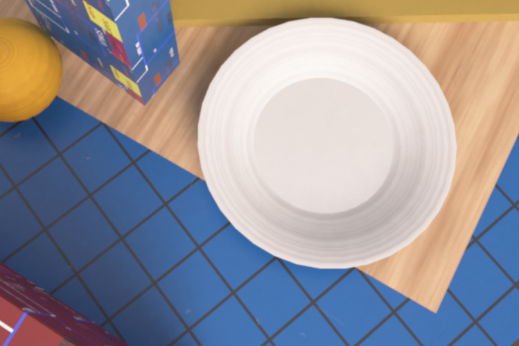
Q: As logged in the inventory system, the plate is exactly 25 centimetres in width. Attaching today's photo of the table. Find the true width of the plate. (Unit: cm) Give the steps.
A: True size = 25.0 cm, as given
There's nothing to calculate: the width is 25.0 cm.
